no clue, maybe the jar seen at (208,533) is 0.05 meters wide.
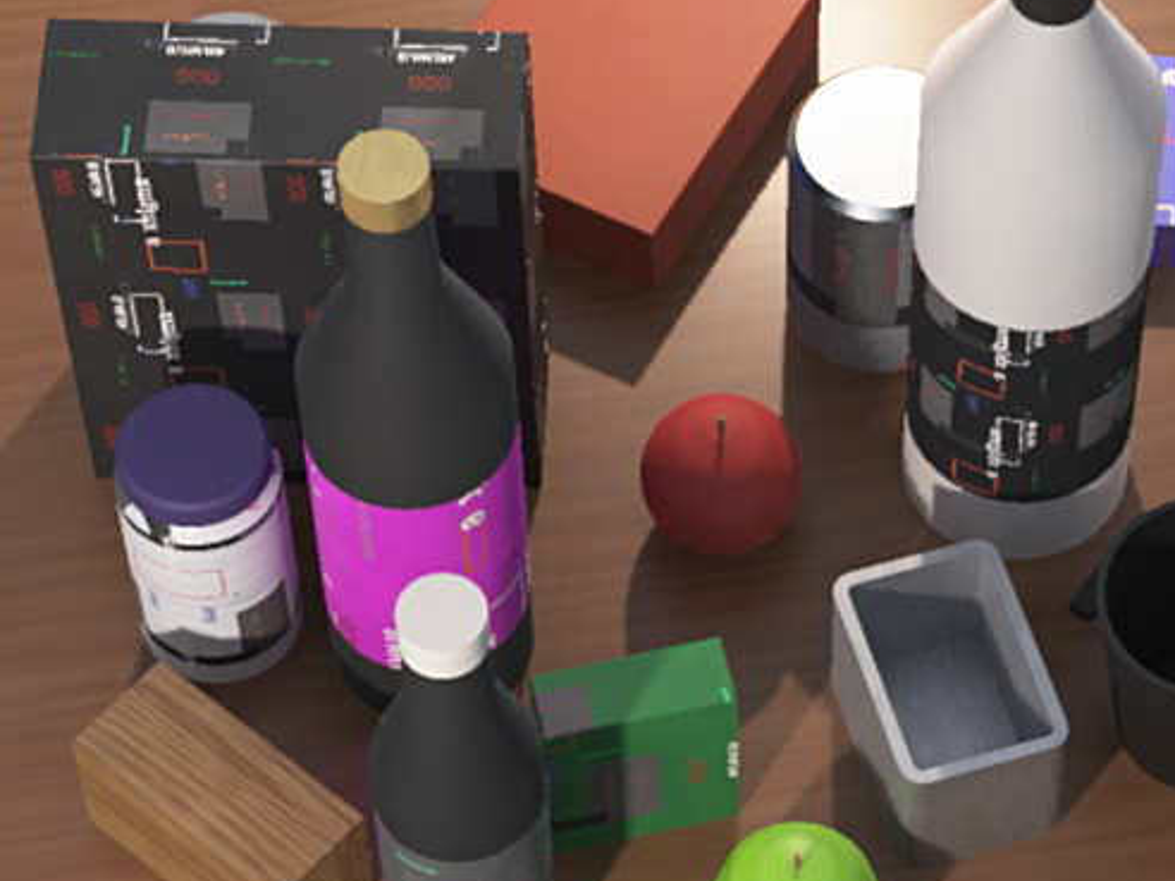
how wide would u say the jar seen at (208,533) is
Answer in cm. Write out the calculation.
Distance: about 179.3 cm
Edge pixels: (126, 546), (286, 519)
Size in the image = sqrt((286 - 126)^2 + (546 - 519)^2) = 162 px
Focal length: about 4950 px
Actual size = distance * size in the image / focal length = 179.3 * 162 / 4950 = 5.9 cm
